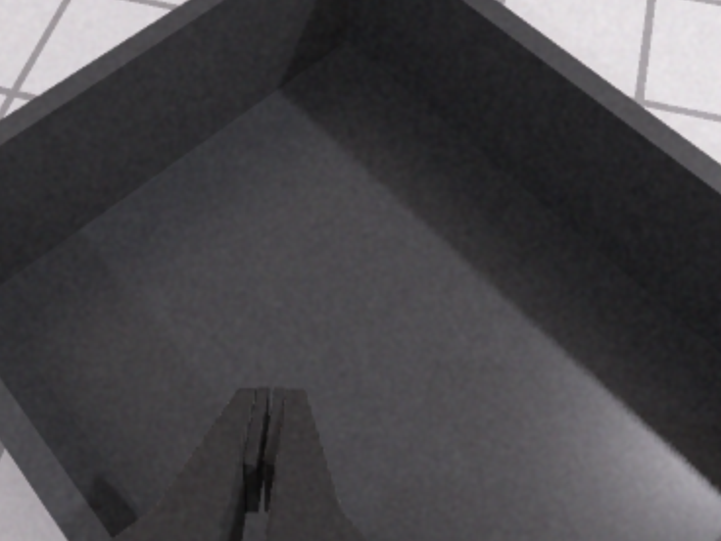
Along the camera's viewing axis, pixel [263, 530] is 17 cm out.
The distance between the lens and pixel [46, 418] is 14.7 cm.
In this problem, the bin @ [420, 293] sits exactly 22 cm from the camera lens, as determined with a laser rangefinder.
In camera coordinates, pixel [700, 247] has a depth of 19.4 cm.
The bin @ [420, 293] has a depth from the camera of 22 cm.
